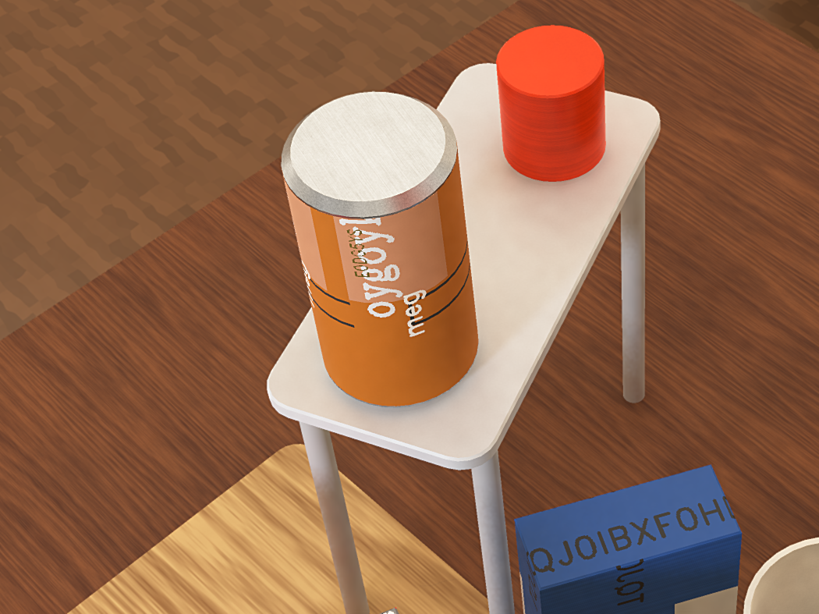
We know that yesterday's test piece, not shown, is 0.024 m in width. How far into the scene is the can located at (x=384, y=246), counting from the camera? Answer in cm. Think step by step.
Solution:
Physical size ≈ 6.4 cm
Opposite edges: (301, 258), (467, 240)
Size in the image = √((467 - 301)² + (258 - 240)²) = 167 px
Focal length ≈ 1790 px
Distance from the camera = focal length · physical size / size in the image = 1790 · 6.4 / 167 = 68.6 cm
